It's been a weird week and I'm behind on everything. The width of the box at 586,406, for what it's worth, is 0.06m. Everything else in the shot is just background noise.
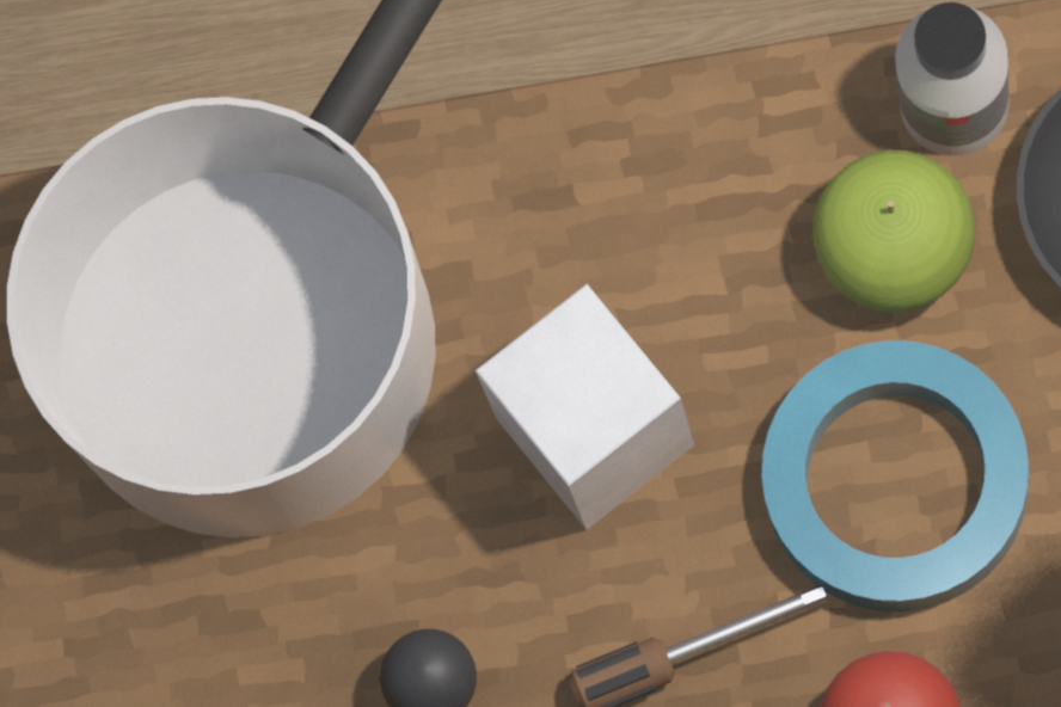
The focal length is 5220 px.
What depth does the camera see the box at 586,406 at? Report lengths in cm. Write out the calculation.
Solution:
True size = 6.0 cm (as stated)
Opposite edges: (525, 455), (647, 358)
Size in pixels = √((647 - 525)² + (455 - 358)²) = 156 px
Depth = focal length × true size / size in pixels = 5220 × 6.0 / 156 = 200.8 cm
